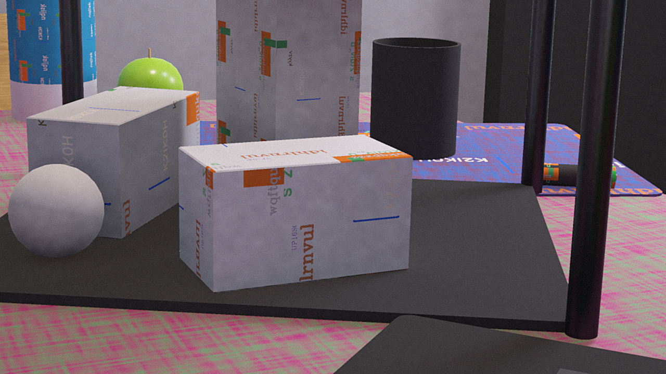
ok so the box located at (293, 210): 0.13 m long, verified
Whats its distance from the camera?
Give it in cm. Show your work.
Physical span = 13.0 cm (as stated)
Edge pixels: (179, 221), (410, 205)
Apparent span = sqrt((410 - 179)^2 + (221 - 205)^2) = 232 px
Focal length: about 1100 px
Depth = focal length * physical span / apparent span = 1100 * 13.0 / 232 = 61.6 cm
